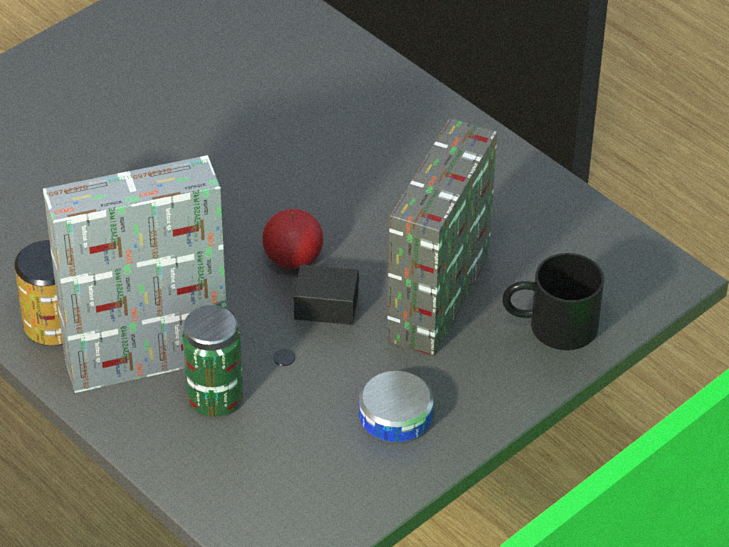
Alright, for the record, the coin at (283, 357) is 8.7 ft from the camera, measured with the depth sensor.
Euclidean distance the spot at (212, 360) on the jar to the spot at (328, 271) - 0.8 ft.
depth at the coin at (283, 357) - 8.7 ft.
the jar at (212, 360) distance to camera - 8.3 ft.
